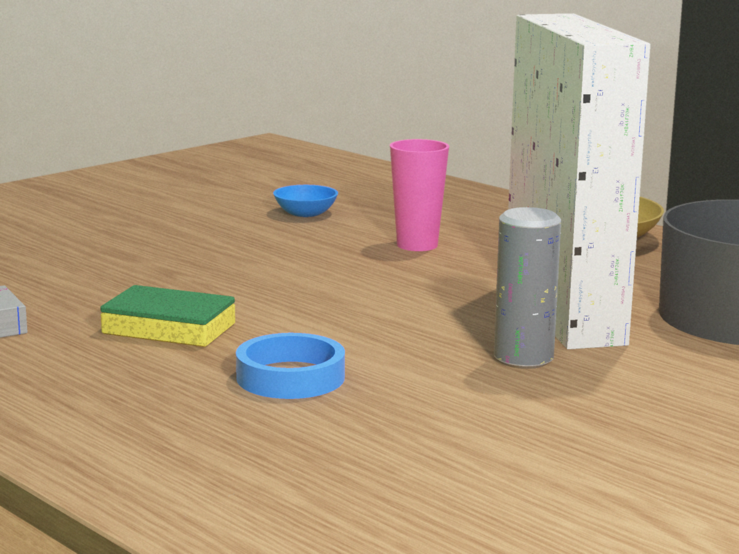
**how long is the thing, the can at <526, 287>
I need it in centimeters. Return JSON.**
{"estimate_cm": 14}

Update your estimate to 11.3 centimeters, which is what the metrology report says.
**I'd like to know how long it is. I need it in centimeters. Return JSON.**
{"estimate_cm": 11.3}

